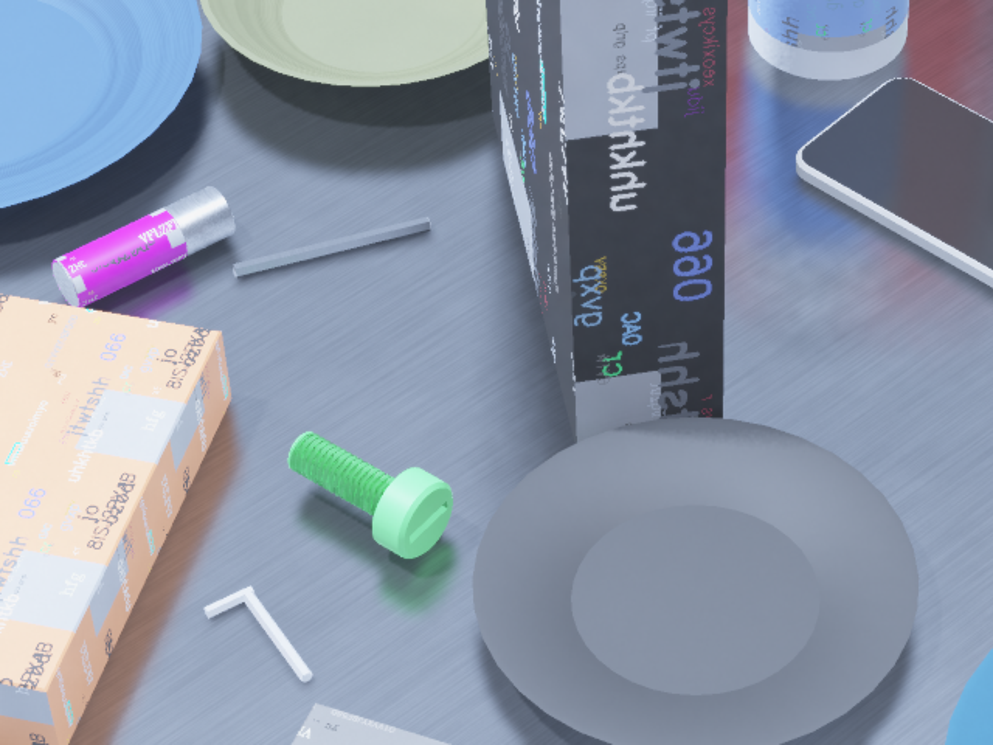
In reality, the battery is 0.02 metres wide.
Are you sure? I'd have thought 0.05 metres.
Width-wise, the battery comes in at 0.02 metres.
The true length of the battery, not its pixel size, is 0.07 metres.
